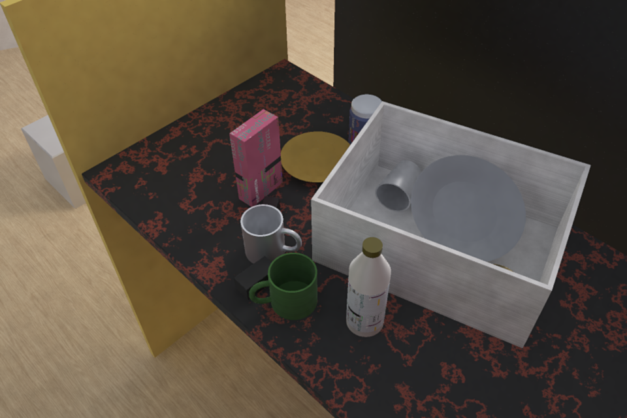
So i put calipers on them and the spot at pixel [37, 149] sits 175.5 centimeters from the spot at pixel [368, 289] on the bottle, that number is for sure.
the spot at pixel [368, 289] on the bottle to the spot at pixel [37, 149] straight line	175.5 centimeters
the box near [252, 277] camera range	106 centimeters
